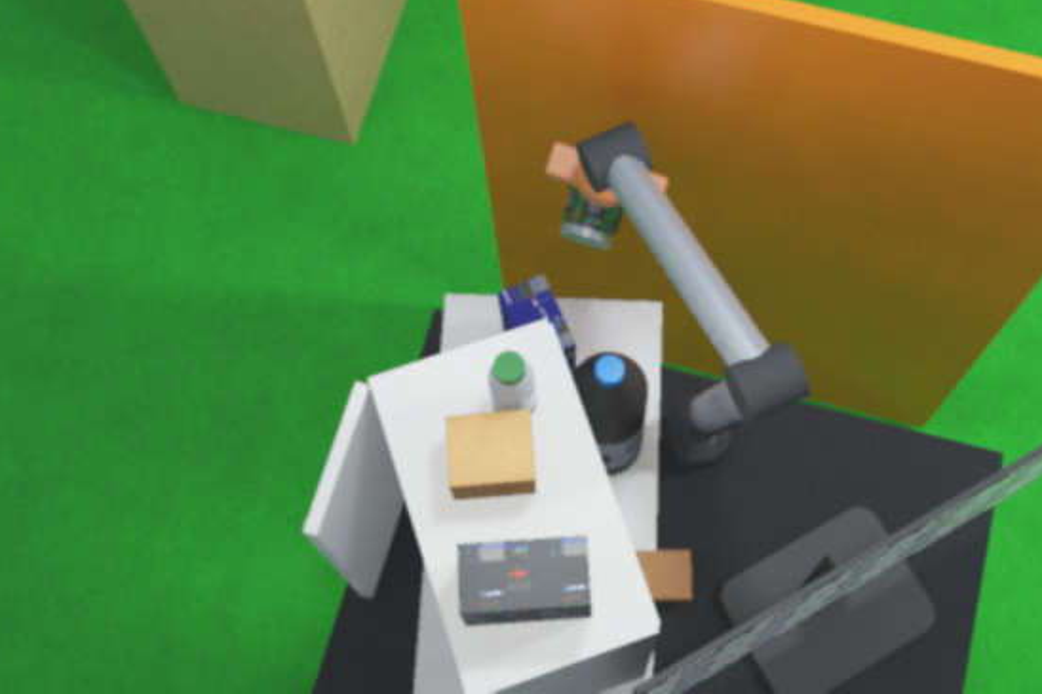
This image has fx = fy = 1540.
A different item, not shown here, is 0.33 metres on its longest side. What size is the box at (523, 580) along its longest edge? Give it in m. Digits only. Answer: 0.12
